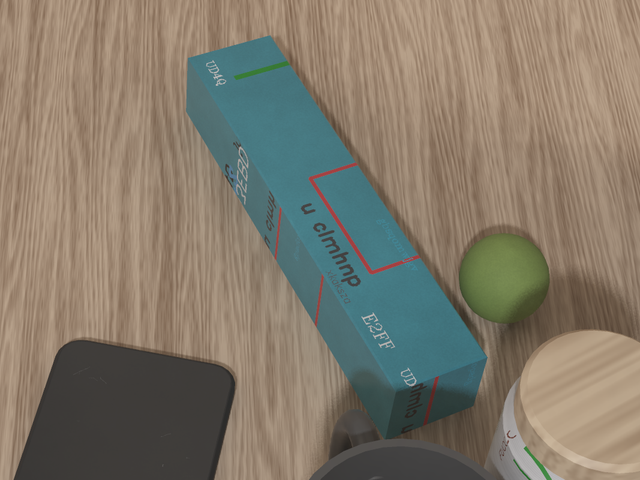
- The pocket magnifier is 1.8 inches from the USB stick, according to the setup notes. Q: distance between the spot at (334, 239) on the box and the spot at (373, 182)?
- Roughly 3.2 inches.
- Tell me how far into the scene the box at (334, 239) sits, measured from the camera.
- Roughly 26.2 inches.
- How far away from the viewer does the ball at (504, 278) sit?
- Roughly 26.1 inches.
